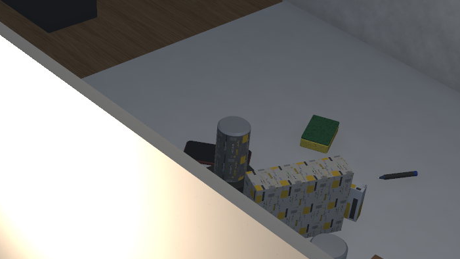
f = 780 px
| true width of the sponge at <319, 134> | 0.07m |
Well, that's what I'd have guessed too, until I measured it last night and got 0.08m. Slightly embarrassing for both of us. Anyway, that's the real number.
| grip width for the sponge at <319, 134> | 0.08m |
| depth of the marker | 2.01m |
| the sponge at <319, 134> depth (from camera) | 2.07m |
